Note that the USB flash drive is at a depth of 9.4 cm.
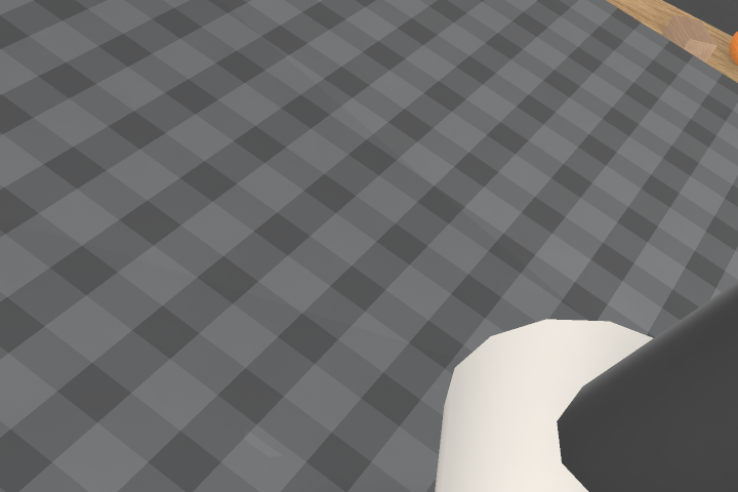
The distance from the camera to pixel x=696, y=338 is 33 cm.
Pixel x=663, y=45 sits 93 cm from the camera.
